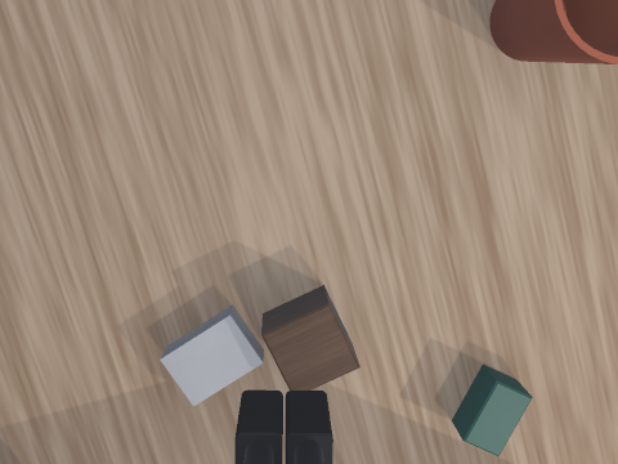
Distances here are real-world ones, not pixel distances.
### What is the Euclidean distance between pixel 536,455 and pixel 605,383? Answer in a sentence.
It comes to 2.6 inches.

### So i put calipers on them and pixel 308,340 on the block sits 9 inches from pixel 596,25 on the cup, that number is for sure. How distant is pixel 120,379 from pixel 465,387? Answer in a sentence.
It comes to 8.7 inches.

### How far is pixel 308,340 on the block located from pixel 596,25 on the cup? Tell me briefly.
Based on your figure, 9 inches.

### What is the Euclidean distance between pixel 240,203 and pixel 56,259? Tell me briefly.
4.7 inches

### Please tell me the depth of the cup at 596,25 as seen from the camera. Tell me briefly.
13.8 inches.

